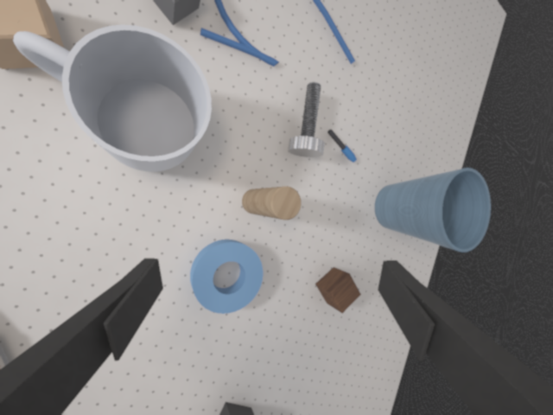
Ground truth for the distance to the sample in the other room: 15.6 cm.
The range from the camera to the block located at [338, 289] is 28.3 cm.
